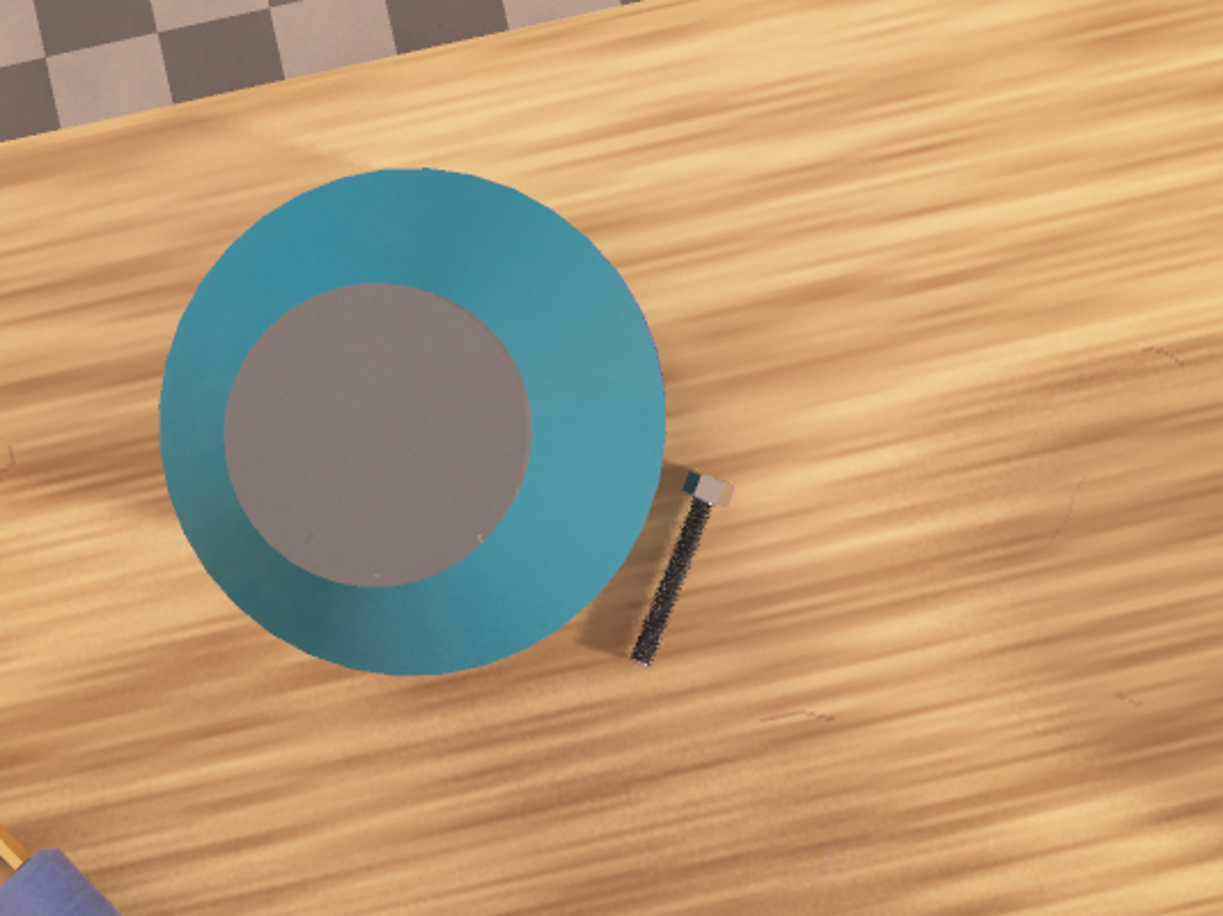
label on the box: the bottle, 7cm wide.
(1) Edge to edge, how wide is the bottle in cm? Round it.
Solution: 7
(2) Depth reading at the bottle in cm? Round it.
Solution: 39
